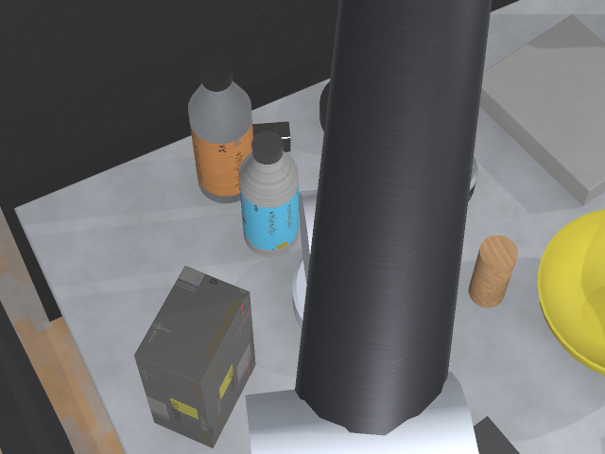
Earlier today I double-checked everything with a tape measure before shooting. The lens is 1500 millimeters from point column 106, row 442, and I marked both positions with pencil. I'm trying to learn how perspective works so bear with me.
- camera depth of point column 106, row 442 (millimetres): 1500
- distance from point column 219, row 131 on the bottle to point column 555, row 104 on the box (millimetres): 324
